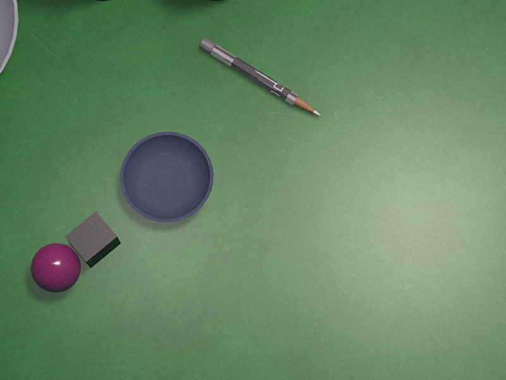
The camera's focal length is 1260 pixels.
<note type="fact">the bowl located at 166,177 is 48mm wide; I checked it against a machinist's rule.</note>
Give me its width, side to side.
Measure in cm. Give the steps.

Real size = 4.8 cm (as stated)
So the width is 4.8 cm.
